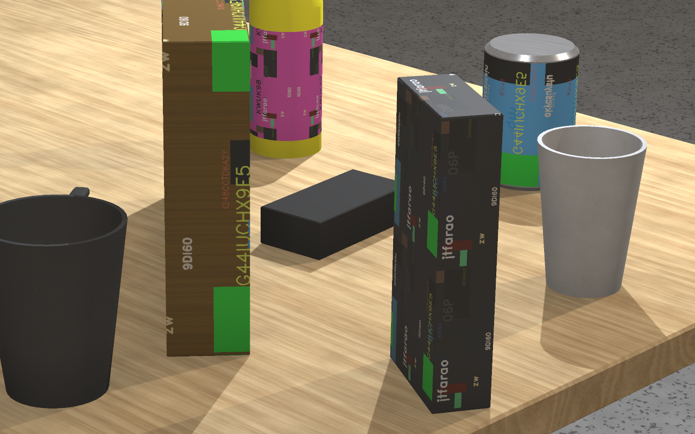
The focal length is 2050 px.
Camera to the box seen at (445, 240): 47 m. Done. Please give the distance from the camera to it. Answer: Roughly 46.8 inches. The 47 m figure must have the wrong number or unit.
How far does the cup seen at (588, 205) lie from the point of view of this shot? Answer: 54 inches
